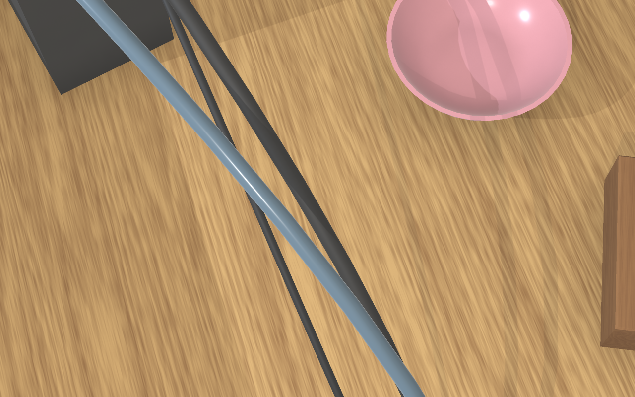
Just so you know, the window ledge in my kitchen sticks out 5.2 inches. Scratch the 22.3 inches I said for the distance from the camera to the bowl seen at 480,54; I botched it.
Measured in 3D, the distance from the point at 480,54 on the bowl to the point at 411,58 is 1.8 inches.
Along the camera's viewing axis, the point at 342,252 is 14 inches out.
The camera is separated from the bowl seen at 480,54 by 26.9 inches.
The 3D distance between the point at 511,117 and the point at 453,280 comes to 4.5 inches.
